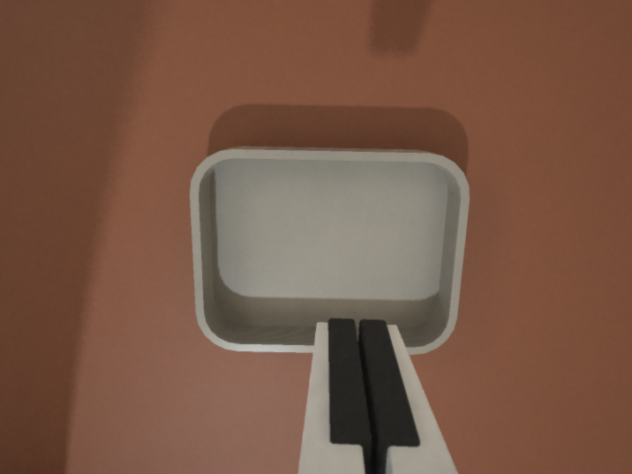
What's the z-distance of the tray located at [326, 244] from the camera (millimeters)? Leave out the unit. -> 236
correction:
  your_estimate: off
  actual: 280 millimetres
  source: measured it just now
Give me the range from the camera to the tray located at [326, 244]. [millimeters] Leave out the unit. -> 280
